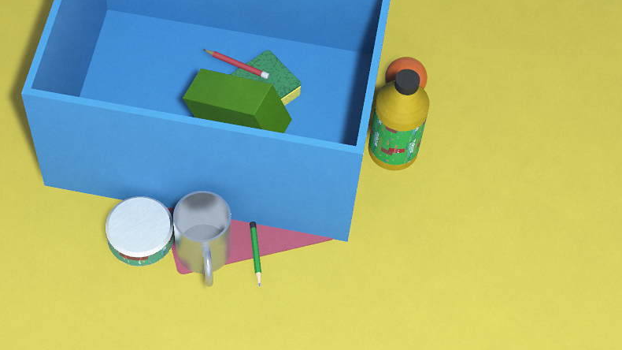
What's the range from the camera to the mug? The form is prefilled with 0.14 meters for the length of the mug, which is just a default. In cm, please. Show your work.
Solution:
True span ~ 10.5 cm
Opposite edges: (201, 191), (201, 273)
Span in pixels = 273 - 191 = 82 px
Focal length ~ 1280 px
Depth = focal length * true span / span in pixels = 1280 * 10.5 / 82 = 163.9 cm
